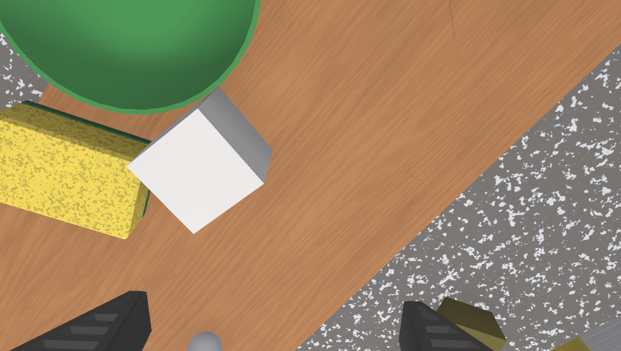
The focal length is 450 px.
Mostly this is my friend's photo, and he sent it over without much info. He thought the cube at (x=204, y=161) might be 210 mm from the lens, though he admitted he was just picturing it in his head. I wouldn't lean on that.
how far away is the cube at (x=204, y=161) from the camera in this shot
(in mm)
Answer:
249 mm
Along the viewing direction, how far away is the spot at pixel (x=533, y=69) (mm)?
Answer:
280 mm
